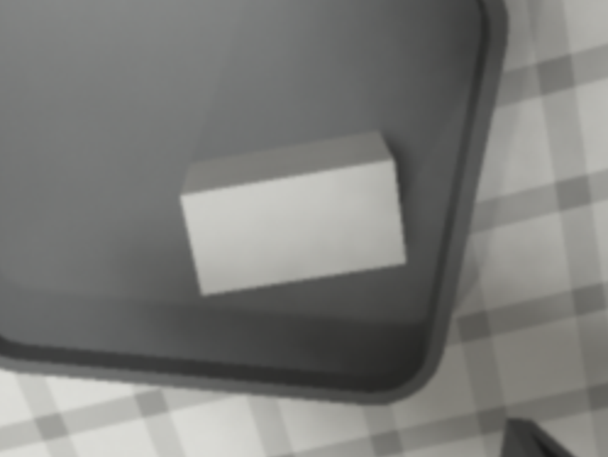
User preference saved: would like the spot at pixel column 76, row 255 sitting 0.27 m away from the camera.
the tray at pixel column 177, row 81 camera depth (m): 0.211
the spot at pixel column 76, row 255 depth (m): 0.225
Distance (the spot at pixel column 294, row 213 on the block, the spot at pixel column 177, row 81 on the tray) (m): 0.046
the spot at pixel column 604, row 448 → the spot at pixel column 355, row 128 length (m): 0.123
